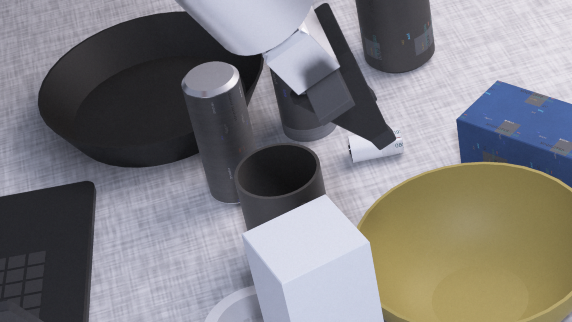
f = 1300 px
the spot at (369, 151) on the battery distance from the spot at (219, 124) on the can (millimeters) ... 156
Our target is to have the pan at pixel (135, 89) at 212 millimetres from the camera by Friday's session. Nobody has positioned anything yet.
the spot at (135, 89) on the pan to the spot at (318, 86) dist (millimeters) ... 767
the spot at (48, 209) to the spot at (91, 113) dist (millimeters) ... 162
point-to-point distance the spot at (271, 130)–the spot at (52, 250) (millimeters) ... 255
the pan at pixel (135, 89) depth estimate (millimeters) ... 1408
